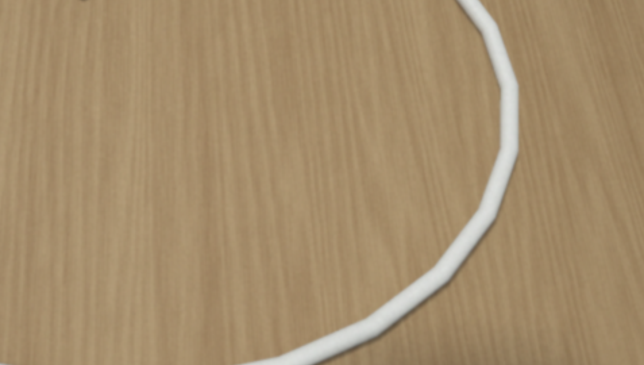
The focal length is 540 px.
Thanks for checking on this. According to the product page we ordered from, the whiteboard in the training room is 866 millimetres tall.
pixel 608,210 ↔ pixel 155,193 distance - 124 millimetres
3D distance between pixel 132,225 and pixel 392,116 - 76 millimetres
